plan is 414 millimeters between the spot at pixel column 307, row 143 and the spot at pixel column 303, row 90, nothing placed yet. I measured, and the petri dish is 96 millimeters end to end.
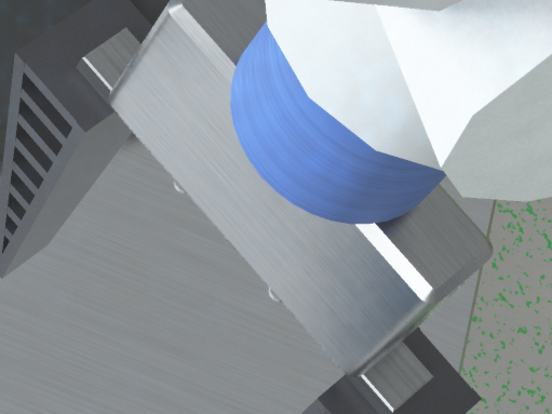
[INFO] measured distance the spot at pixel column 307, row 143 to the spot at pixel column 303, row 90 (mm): 14
